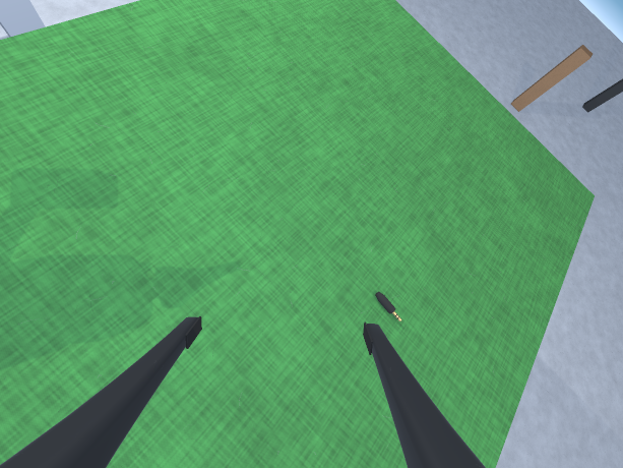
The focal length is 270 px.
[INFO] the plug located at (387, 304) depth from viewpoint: 0.3 m
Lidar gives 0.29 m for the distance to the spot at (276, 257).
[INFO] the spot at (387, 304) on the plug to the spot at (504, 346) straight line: 0.172 m
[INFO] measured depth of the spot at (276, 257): 0.29 m
